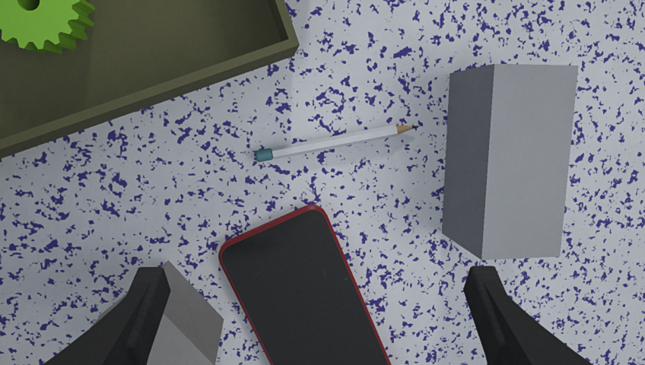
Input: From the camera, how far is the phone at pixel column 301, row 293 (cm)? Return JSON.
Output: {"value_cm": 26}
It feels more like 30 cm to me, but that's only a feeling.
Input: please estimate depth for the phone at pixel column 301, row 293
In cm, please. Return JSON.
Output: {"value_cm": 26}
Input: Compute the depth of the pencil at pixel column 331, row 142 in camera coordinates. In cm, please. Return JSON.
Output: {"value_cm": 24.9}
